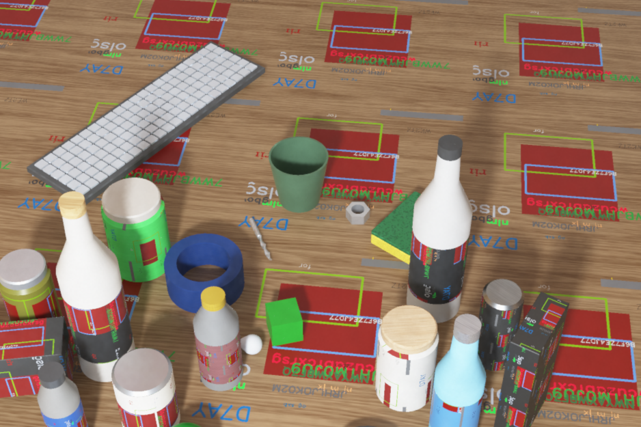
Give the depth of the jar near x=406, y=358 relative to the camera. about 1.31 metres
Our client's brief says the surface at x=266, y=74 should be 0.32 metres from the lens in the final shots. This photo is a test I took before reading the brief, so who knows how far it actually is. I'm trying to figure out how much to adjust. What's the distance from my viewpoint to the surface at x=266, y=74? about 1.9 metres
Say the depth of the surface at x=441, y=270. about 1.42 metres
